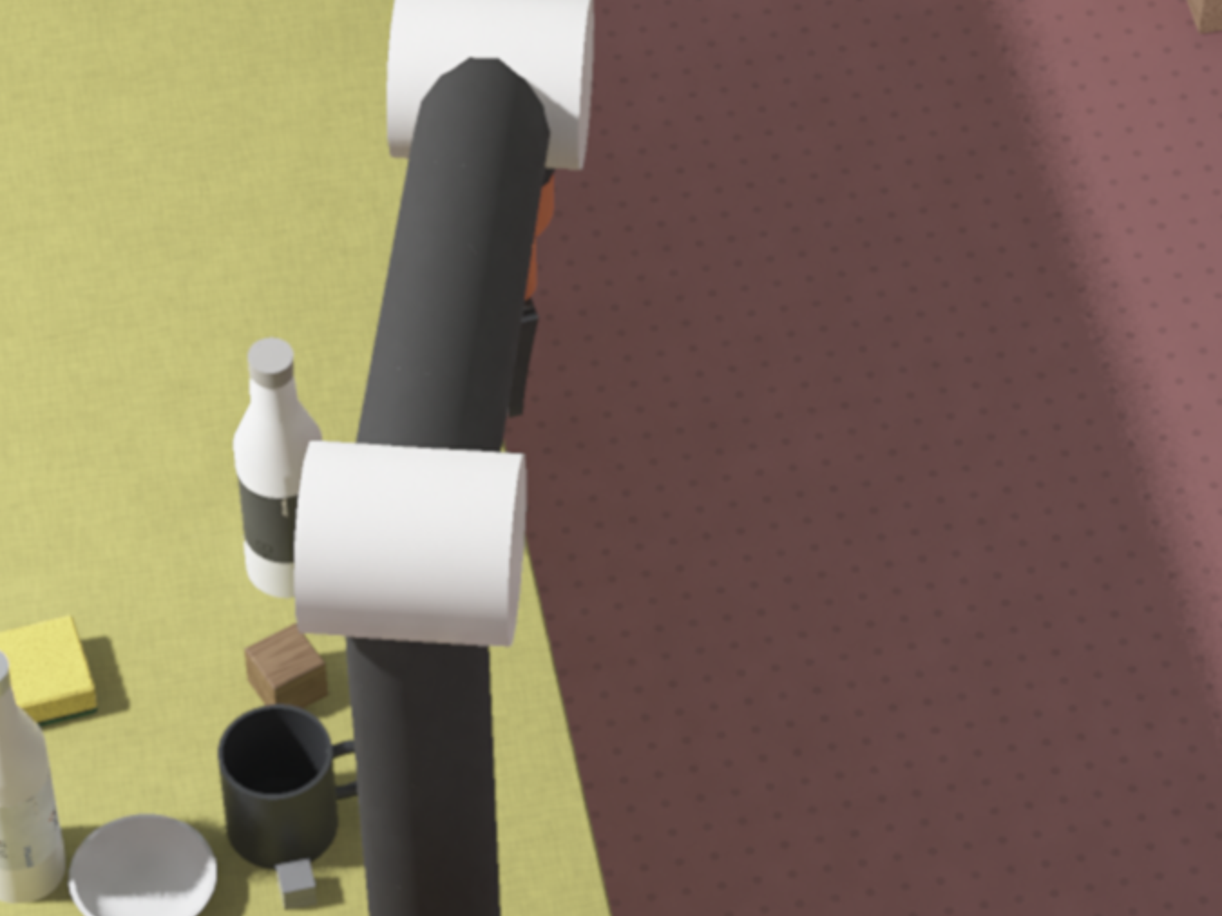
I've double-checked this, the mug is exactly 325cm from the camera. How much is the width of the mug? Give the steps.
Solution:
Depth = 325.0 cm (as stated)
Edges: (221, 793), (334, 780)
Size in the image = √((334 - 221)² + (793 - 780)²) = 114 px
Focal length ≈ 5020 px
True size = depth × size in the image / focal length = 325.0 × 114 / 5020 = 7.4 cm
